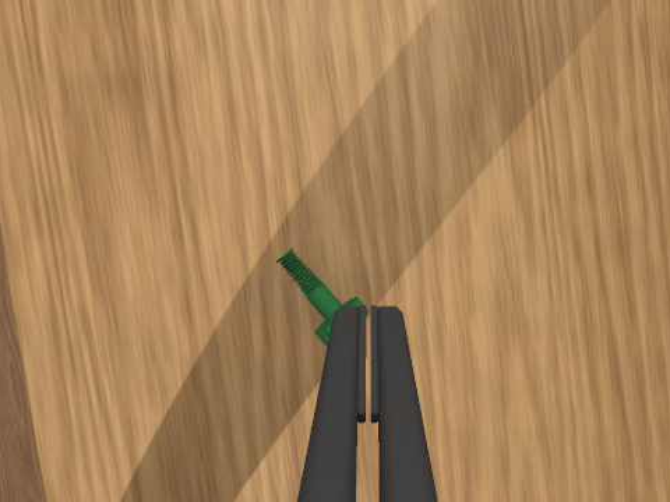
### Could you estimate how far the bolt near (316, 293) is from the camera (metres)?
I'd estimate 0.427 m.

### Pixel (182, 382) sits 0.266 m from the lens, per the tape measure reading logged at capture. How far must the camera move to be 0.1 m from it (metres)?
Going by the figure you gave, it's 0.166 m.

